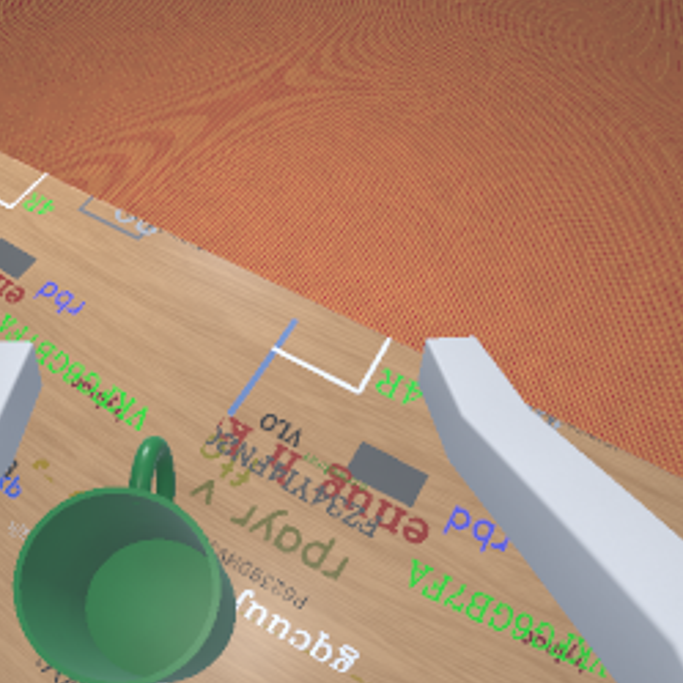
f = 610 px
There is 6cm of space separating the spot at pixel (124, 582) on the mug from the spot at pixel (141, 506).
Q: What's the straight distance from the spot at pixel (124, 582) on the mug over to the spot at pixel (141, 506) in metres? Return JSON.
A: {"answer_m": 0.06}
